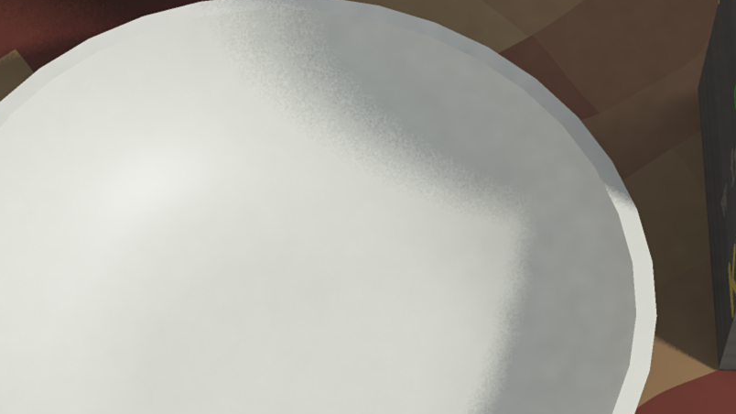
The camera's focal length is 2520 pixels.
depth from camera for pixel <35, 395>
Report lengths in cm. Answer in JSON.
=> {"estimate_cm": 38.7}
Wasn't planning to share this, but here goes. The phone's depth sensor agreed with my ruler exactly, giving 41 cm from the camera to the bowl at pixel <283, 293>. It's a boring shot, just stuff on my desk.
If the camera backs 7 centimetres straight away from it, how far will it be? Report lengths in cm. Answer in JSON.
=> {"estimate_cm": 48}
